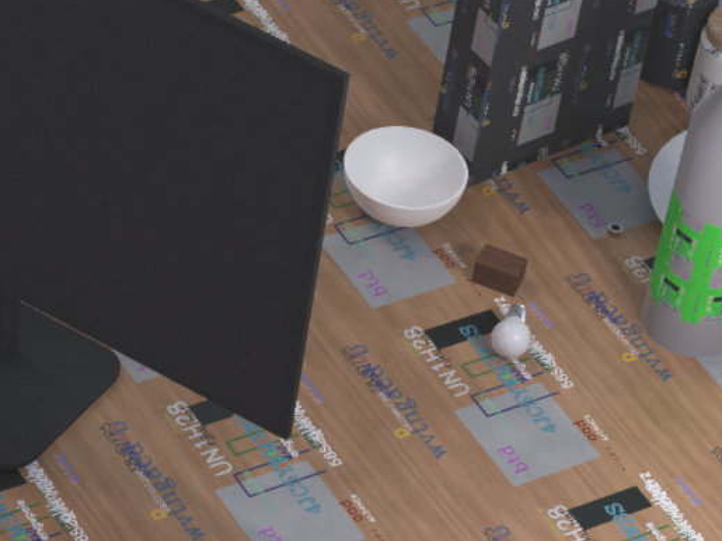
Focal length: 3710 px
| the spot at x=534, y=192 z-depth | 11.2 feet. |
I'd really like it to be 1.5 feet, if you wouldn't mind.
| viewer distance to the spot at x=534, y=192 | 11.2 feet. |
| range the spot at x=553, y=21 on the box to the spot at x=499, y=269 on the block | 0.8 feet. |
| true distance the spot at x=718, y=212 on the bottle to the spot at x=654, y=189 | 0.8 feet. |
